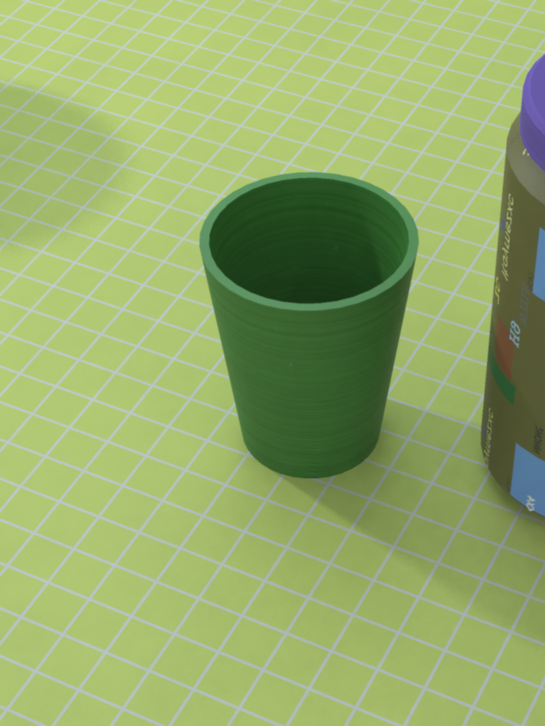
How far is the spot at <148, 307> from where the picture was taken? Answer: The depth is 61.5 cm.
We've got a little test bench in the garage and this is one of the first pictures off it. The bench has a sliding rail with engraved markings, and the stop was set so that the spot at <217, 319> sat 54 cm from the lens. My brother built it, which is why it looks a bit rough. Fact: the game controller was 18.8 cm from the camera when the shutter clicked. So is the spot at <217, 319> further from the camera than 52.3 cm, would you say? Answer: yes
